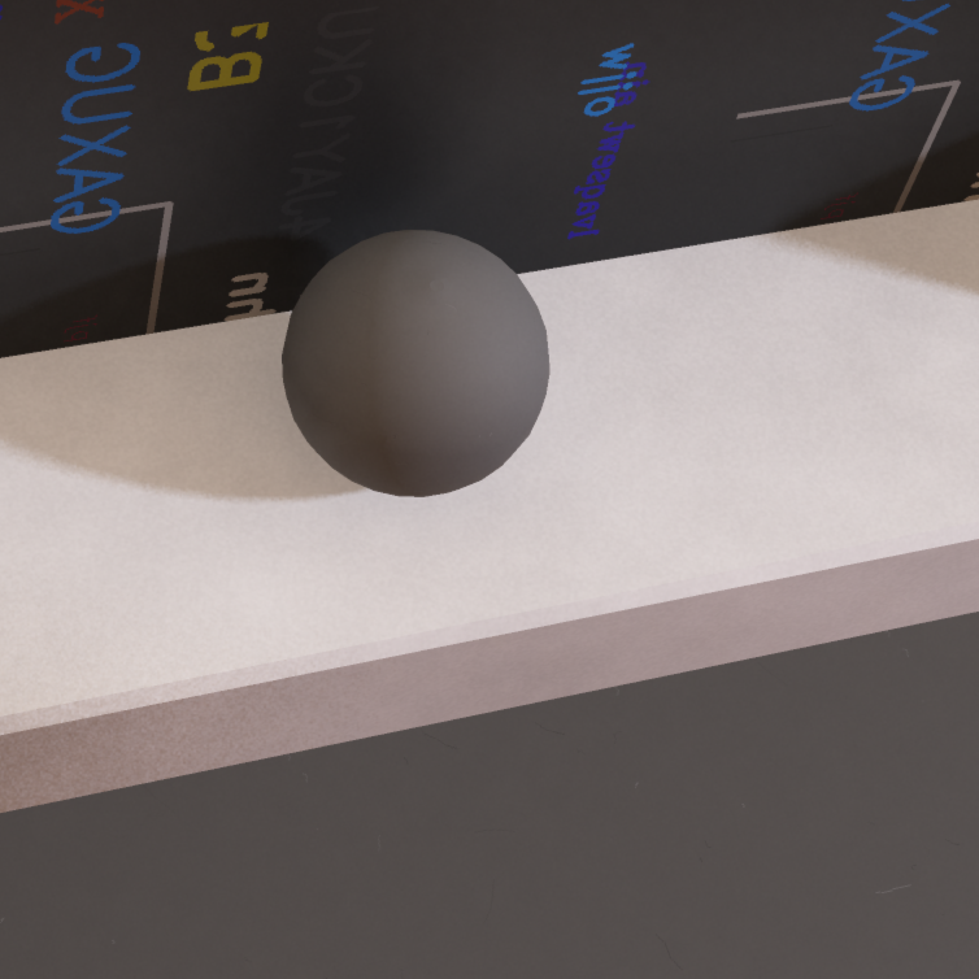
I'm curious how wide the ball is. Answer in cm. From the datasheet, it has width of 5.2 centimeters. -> The true width of the ball is 5.2 centimeters.
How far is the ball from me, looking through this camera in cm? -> The ball has a depth from the camera of 61.7 centimeters.
